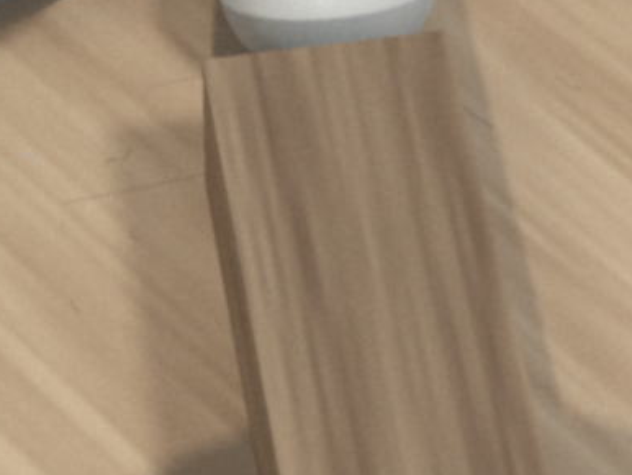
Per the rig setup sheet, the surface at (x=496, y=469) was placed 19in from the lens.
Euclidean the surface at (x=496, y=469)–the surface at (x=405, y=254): 1.5in
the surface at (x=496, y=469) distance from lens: 19in
